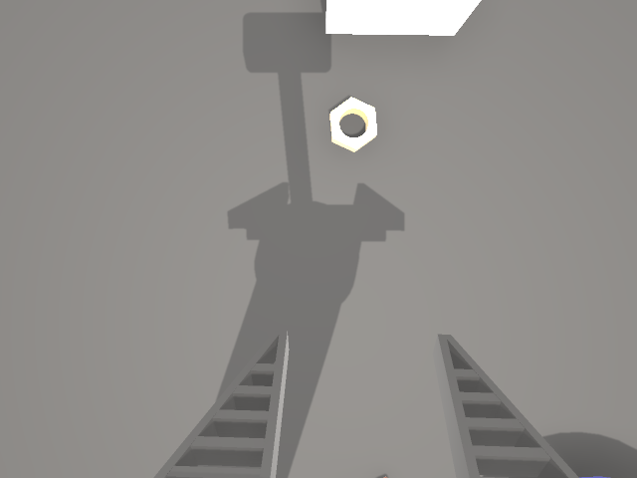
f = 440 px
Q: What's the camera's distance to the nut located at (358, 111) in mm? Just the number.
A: 318
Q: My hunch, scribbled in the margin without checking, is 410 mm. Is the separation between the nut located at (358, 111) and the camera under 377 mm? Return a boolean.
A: true
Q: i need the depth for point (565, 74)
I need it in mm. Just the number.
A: 327
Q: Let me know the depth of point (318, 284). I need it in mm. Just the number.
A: 340
